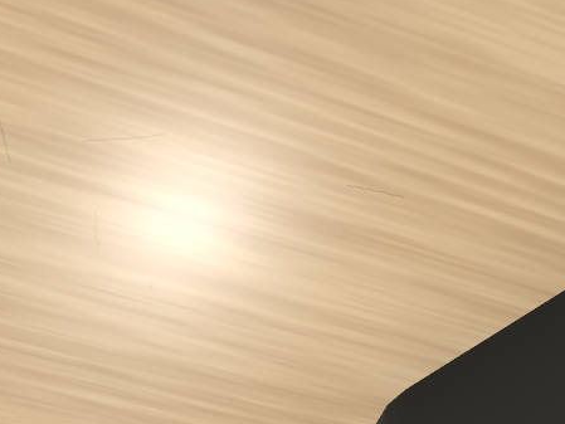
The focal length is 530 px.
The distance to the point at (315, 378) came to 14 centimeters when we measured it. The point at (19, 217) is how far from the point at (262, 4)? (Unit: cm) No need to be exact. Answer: 7 centimeters
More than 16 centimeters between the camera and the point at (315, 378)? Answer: no
